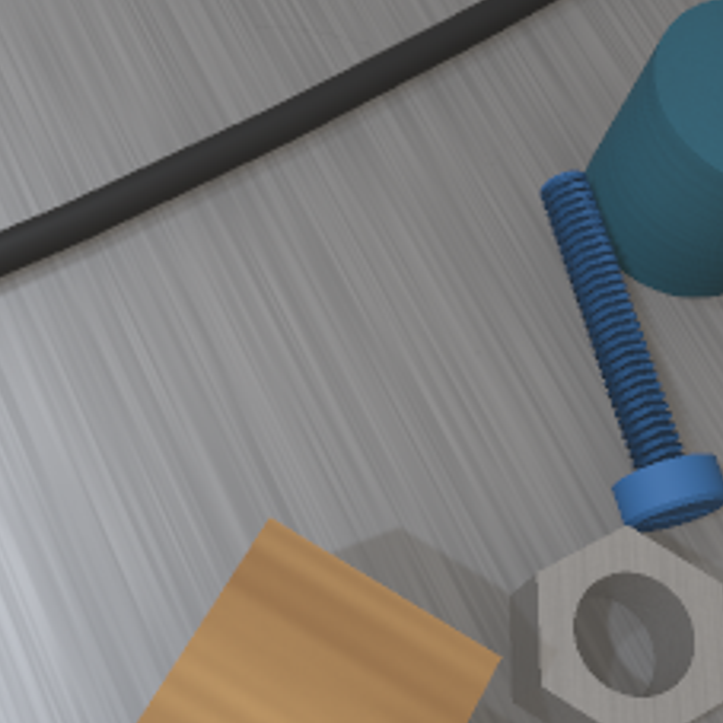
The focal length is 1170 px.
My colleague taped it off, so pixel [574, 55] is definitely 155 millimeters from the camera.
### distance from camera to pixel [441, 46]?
147 millimeters

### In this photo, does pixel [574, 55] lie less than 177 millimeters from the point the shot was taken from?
Yes

